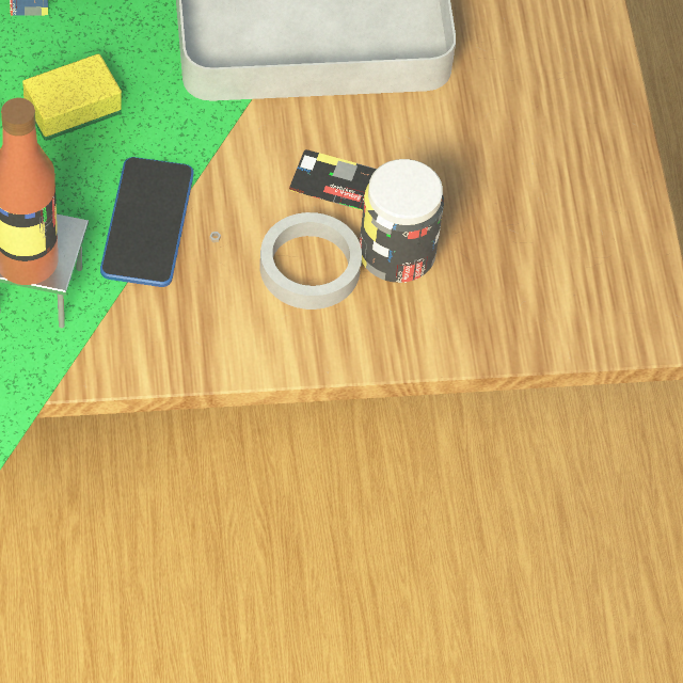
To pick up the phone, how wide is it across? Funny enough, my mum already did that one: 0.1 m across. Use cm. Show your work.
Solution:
Real span = 10.0 cm (as stated)
Answer: 10.0 cm
